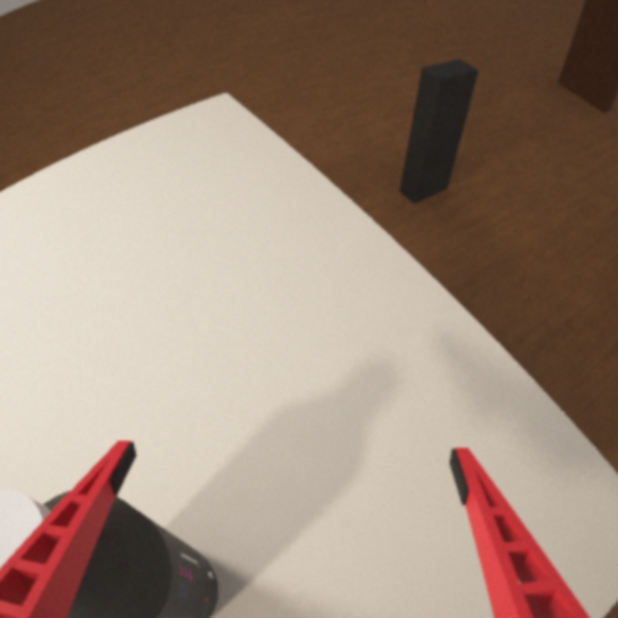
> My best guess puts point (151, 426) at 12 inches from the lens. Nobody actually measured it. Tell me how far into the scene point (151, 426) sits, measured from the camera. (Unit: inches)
13.9 inches
